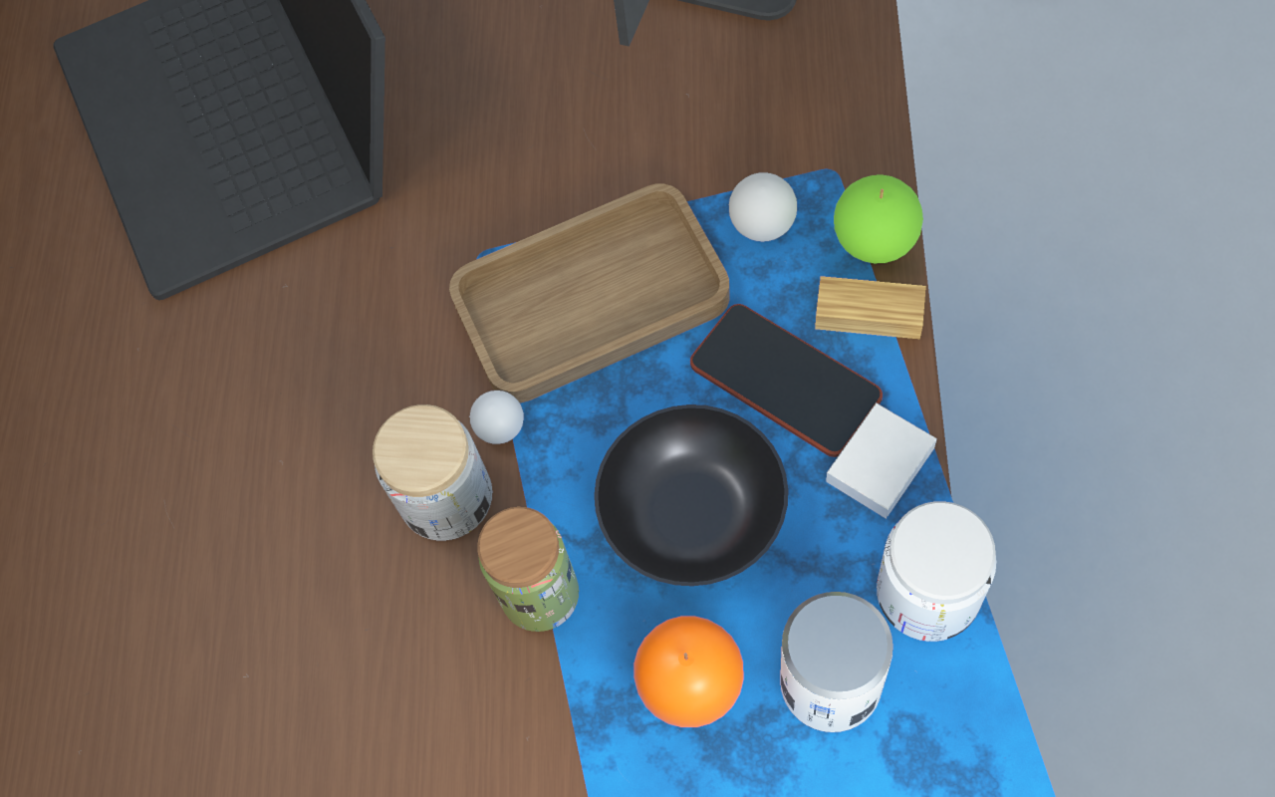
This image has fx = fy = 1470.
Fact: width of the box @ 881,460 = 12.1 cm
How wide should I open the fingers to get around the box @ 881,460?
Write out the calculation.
True span ≈ 12.1 cm (given)
So the width is 12.1 cm.
